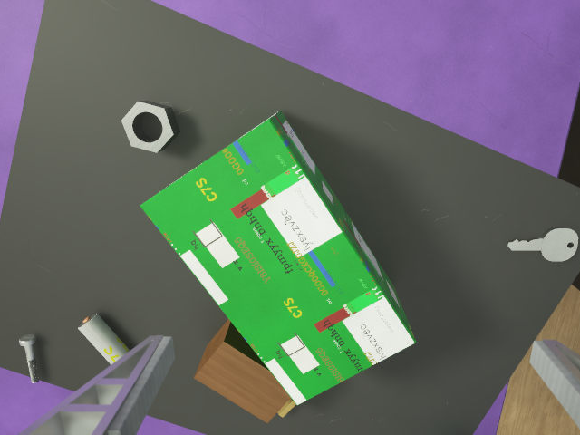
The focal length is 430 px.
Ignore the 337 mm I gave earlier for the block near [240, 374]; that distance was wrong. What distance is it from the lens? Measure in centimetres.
26.5 cm.
